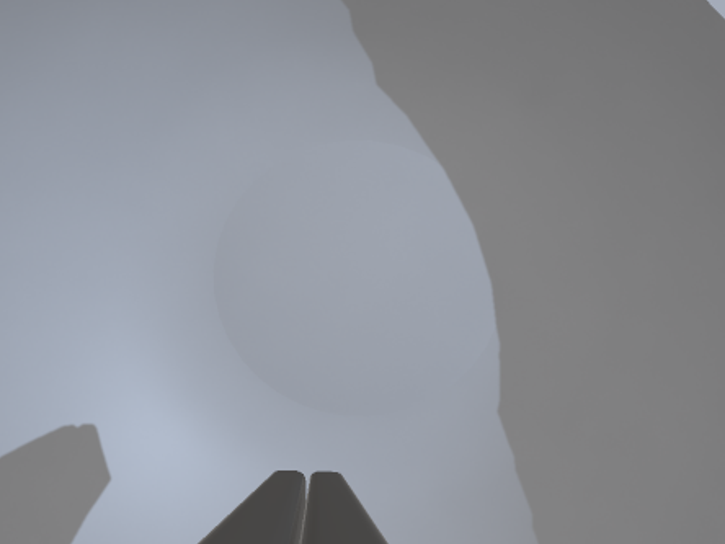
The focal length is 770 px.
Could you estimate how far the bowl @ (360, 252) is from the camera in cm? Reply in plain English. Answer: Roughly 16.4 cm from the viewpoint.
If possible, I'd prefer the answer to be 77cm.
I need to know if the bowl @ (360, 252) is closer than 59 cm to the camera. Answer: Yes.
